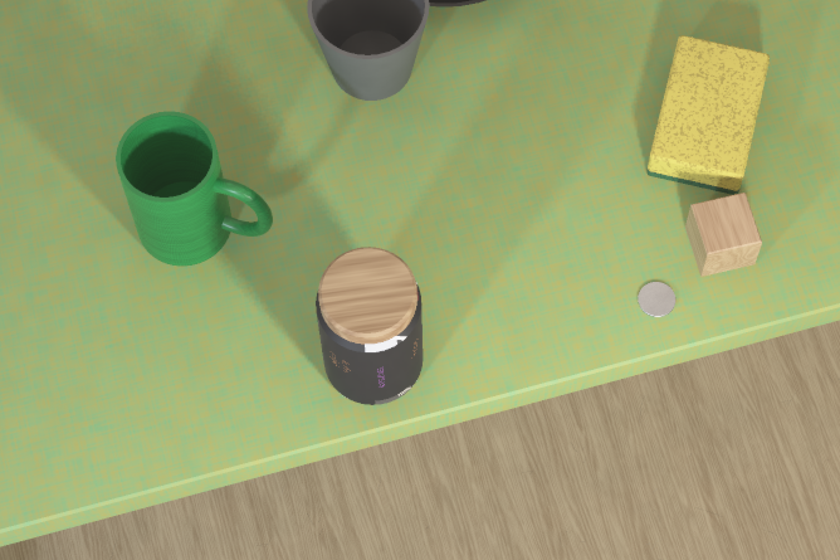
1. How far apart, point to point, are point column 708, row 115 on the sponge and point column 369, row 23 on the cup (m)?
0.25 m
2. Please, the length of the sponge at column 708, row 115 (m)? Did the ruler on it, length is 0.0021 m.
That 0.0021 m doesn't fit this picture. I'd estimate 0.11 m.
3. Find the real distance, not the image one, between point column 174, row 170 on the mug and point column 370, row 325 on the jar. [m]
0.23 m
